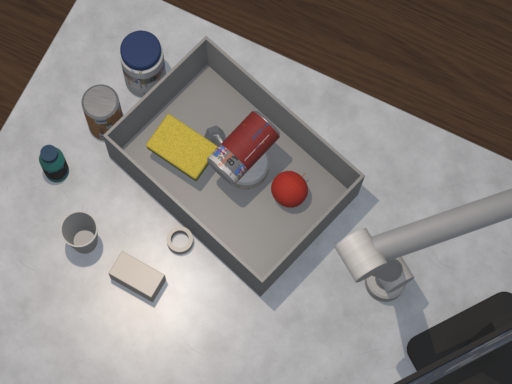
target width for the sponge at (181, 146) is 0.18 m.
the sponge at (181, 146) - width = 0.07 m
